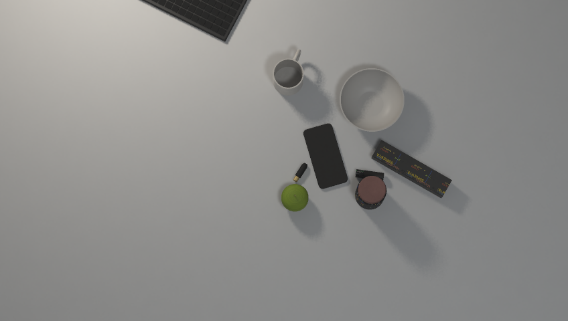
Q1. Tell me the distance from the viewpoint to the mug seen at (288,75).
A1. Approximately 3.8 m.

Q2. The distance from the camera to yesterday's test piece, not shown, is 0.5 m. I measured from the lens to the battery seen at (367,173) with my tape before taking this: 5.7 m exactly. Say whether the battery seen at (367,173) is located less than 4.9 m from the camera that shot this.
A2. No.

